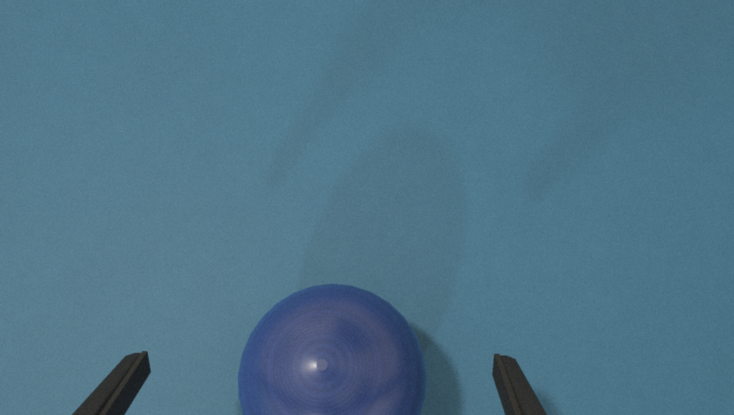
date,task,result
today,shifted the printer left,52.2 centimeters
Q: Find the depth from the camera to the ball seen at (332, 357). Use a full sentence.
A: Measured from the camera, the ball seen at (332, 357) is 9.7 centimeters away.
